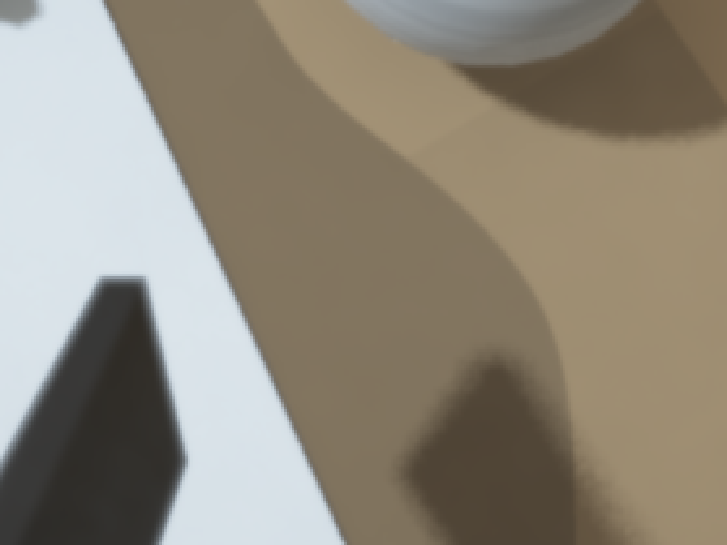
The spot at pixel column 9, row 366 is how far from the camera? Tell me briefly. The camera is 116 millimetres from the spot at pixel column 9, row 366.
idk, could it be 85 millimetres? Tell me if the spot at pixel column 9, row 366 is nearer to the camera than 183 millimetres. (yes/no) Yes.
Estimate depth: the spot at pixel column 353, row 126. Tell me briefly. 118 millimetres from the camera.
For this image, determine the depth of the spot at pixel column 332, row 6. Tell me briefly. Around 119 millimetres.
